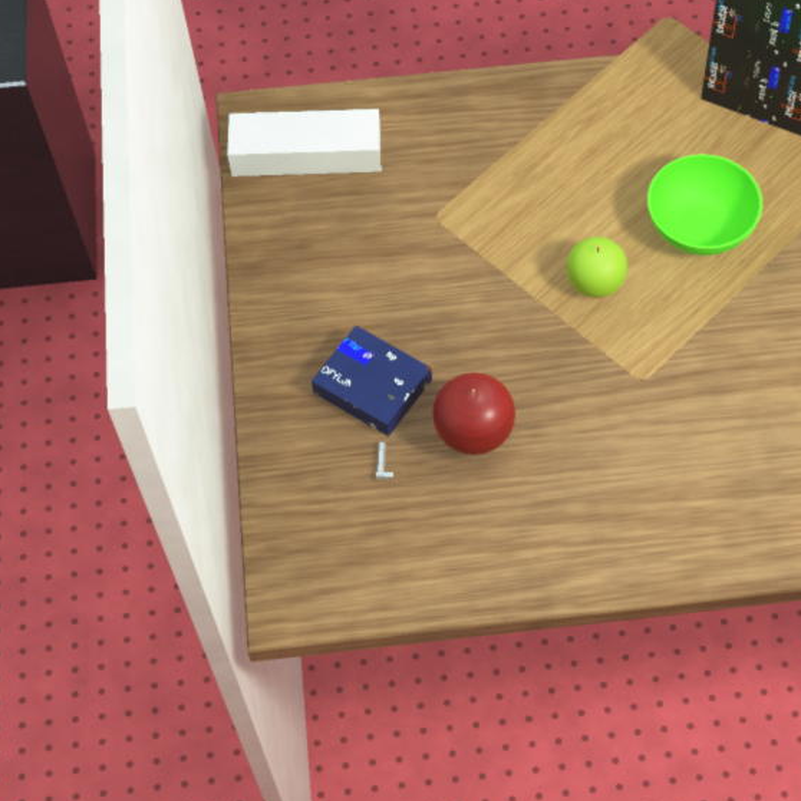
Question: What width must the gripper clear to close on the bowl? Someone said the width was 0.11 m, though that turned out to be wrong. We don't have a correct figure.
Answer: 0.12 m.

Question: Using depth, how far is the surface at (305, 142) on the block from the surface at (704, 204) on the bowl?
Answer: 0.45 m.

